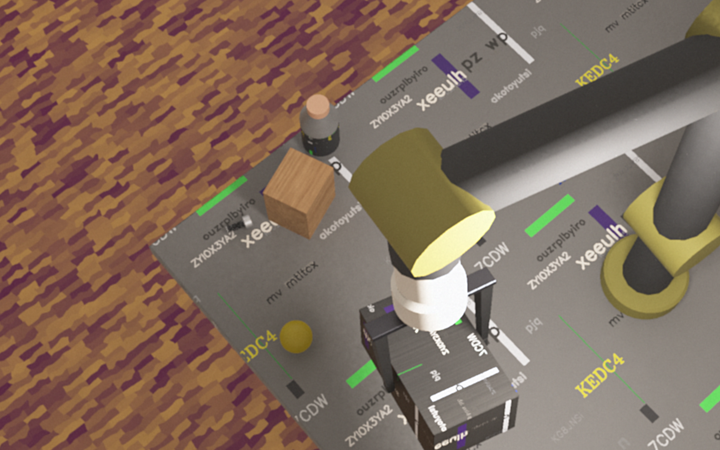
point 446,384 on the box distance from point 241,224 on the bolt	52 centimetres
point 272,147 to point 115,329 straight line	55 centimetres
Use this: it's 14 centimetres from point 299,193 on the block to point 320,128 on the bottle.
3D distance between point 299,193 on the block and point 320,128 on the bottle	14 centimetres
